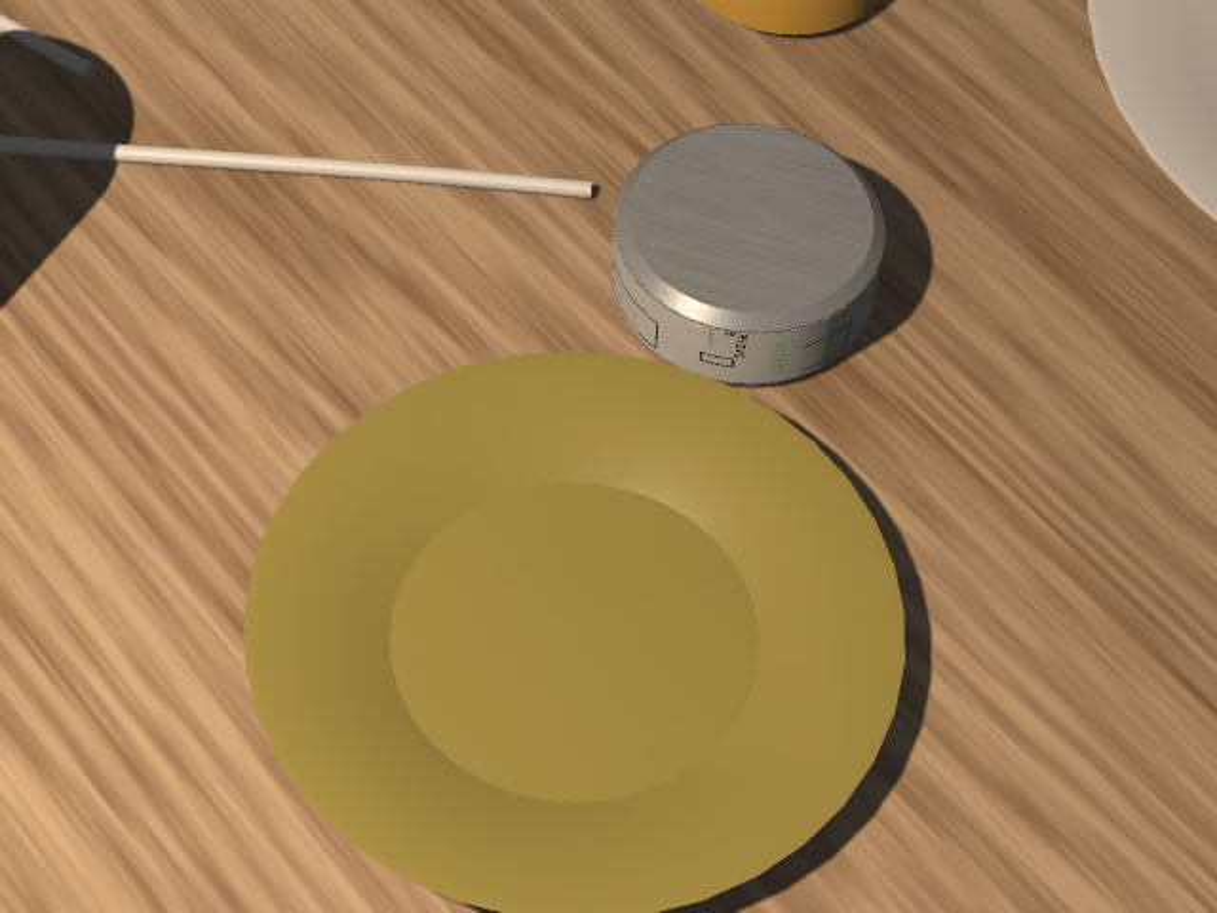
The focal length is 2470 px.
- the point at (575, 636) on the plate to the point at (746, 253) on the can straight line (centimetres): 13.3
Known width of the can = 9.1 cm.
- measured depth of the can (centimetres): 83.6
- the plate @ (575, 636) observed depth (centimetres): 78.8
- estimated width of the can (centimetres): 9.1
